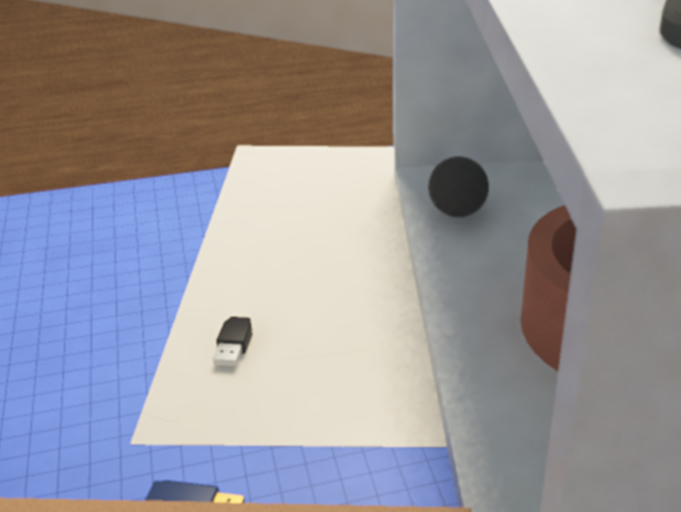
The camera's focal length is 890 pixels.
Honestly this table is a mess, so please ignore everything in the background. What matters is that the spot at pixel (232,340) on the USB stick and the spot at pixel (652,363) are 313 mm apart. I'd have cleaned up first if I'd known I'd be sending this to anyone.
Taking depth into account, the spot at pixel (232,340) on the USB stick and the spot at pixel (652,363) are 313 mm apart.
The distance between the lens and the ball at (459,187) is 522 mm.
